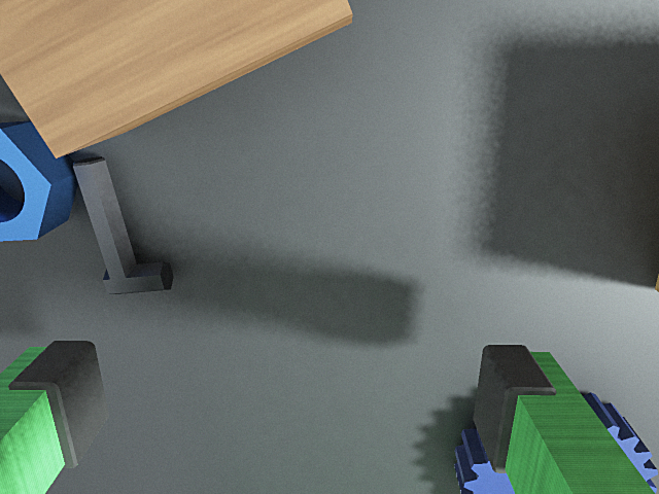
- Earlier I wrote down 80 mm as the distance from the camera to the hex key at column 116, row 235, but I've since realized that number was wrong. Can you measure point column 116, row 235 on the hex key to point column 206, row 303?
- 30 mm
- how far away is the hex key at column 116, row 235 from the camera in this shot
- 118 mm
